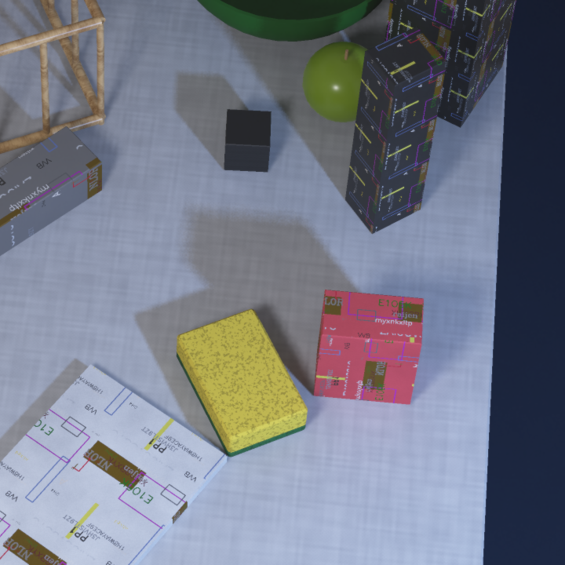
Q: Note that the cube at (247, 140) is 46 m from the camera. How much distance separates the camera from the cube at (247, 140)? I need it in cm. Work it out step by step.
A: 46 m can't be right, so I'll go by the picture.
Physical span ≈ 3.5 cm
Endpoints: (225, 139), (269, 141)
Apparent span = √((269 − 225)² + (141 − 139)²) = 44 px
Focal length ≈ 2520 px
Distance from the camera = focal length × physical span / apparent span = 2520 × 3.5 / 44 = 200.5 cm
